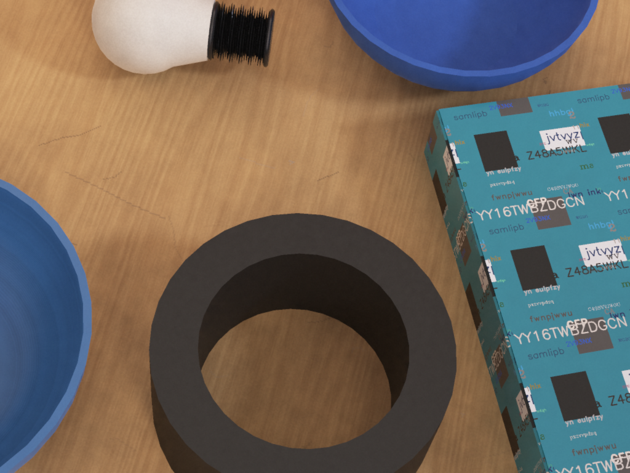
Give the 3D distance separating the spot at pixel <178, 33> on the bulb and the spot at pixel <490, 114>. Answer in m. ~0.13 meters
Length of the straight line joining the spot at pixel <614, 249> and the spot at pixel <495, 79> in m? ~0.09 meters
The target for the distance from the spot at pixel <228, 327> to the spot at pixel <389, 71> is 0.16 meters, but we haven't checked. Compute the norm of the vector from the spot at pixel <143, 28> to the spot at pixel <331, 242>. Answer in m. ~0.13 meters
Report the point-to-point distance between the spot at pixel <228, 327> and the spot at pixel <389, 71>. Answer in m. ~0.15 meters
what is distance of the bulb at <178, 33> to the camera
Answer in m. ~0.56 meters
